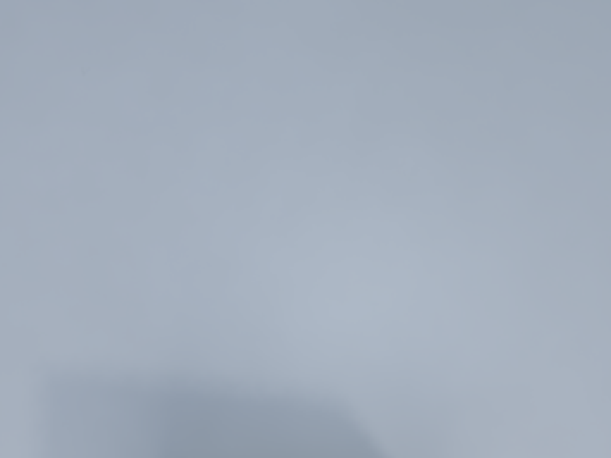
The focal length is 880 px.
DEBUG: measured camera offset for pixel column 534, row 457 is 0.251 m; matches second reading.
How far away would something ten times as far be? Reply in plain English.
That comes to 2.51 m.
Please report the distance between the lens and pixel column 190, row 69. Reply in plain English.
That's 0.262 m.
